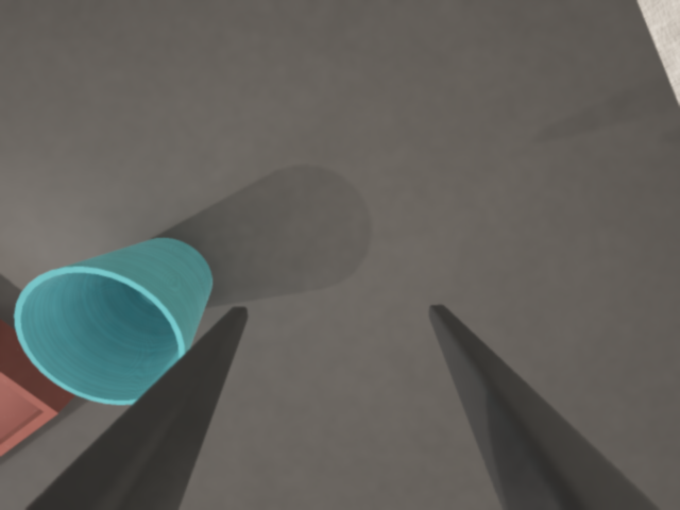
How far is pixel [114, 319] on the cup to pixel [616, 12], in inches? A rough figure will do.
14
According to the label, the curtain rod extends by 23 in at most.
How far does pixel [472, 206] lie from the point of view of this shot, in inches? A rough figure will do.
9
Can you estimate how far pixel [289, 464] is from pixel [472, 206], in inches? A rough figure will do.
11
